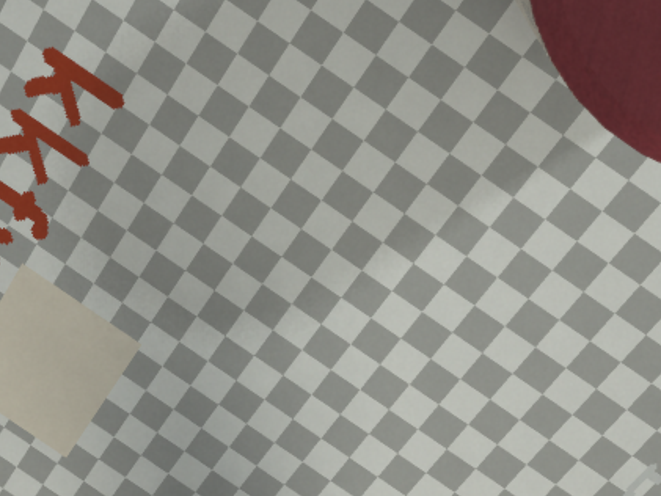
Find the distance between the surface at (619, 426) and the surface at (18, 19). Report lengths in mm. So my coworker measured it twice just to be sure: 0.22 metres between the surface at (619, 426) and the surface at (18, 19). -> 220 millimeters
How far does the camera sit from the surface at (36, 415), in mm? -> 327 millimeters
